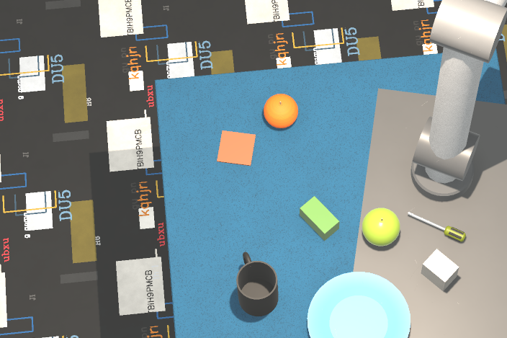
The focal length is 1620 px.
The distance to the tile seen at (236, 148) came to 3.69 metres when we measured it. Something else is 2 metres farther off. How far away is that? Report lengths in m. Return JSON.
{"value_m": 5.69}
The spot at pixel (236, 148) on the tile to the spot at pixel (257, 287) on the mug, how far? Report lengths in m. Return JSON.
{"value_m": 0.34}
